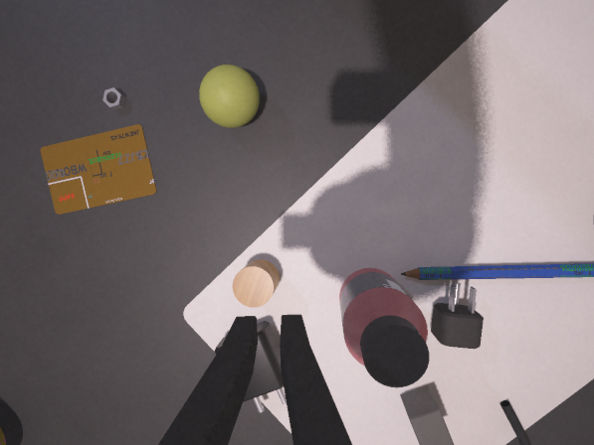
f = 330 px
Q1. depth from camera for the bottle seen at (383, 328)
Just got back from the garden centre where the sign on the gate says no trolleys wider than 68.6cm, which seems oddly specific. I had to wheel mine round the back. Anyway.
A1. That's 15.1cm.

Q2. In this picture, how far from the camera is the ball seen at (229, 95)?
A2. That's 20.6cm.

